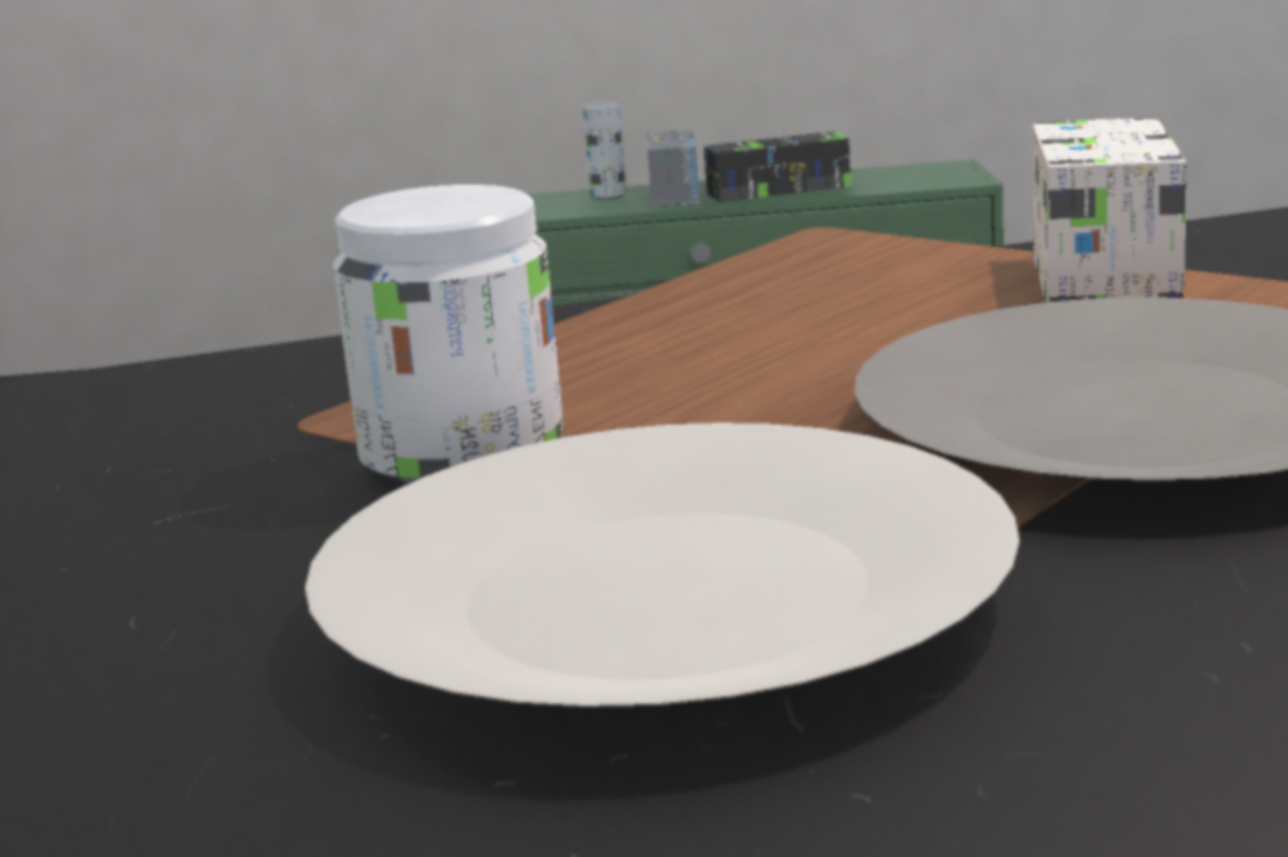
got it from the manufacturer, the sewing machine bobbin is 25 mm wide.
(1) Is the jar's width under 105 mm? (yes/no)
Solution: yes
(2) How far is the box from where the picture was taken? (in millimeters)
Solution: The camera sees the box at a depth of 925 mm.
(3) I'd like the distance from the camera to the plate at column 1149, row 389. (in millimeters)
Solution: The camera is separated from the plate at column 1149, row 389 by 821 mm.
